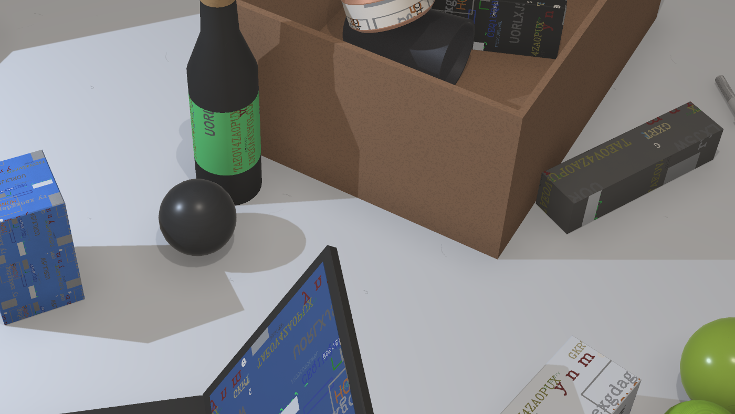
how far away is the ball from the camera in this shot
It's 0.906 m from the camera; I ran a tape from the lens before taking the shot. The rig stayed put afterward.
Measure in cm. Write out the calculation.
Distance from the camera = 90.6 cm, as given
There's nothing to calculate: the depth is 90.6 cm.
